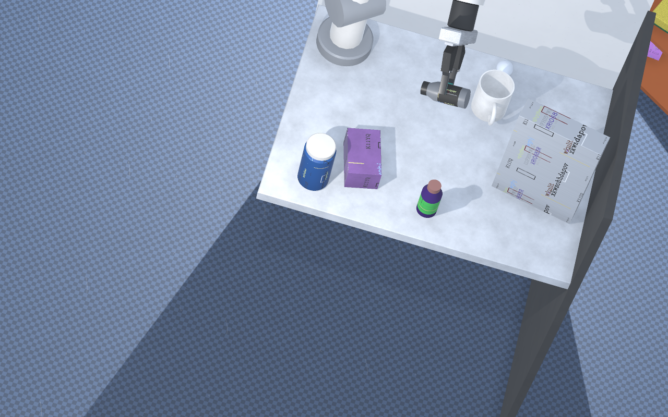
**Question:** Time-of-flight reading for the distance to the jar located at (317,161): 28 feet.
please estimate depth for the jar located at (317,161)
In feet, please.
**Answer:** 28

